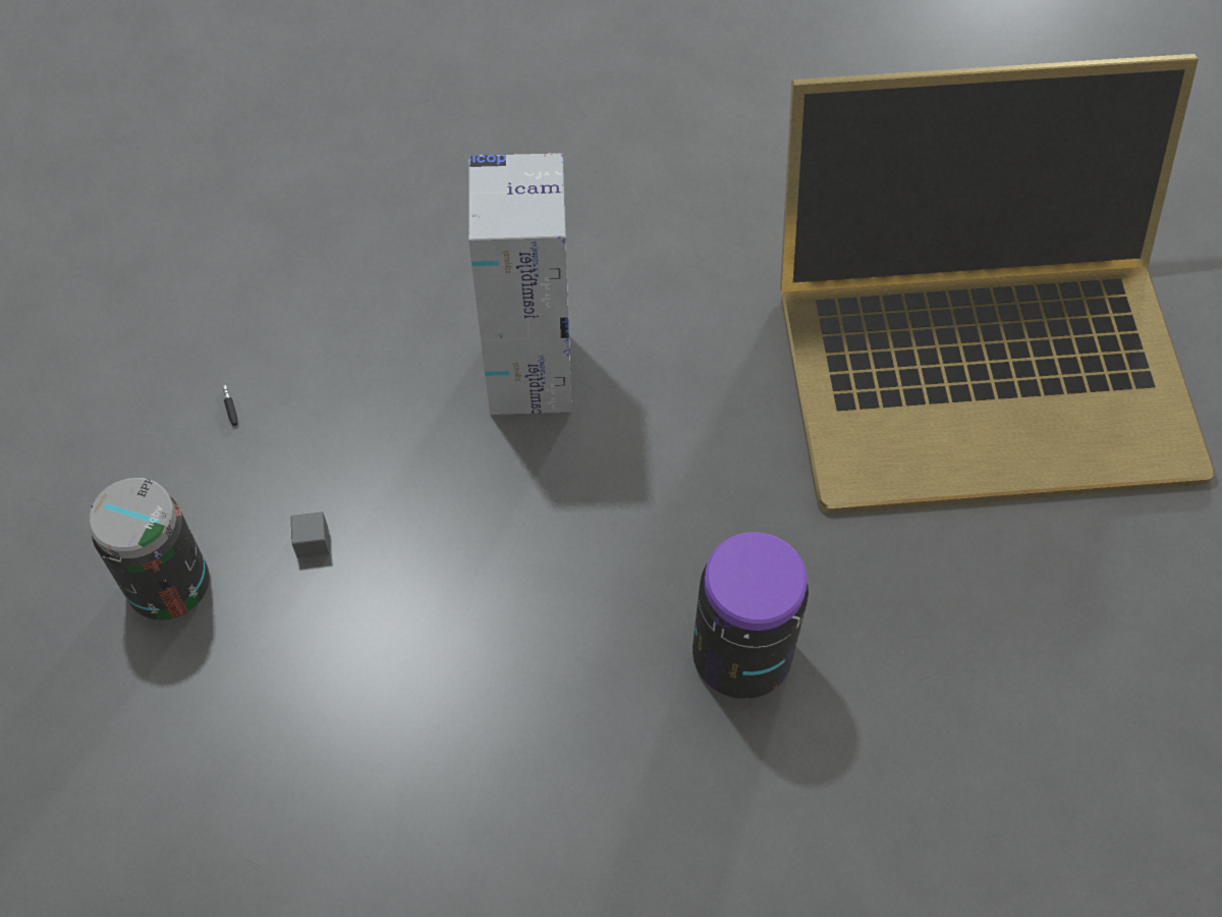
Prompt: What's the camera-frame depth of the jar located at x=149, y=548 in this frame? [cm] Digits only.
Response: 108.8

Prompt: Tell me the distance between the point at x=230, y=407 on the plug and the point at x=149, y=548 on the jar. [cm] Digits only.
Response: 20.9

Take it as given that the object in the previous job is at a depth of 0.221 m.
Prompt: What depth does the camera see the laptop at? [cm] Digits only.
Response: 132.7

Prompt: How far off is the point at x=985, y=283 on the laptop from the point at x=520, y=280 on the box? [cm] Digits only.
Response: 43.6

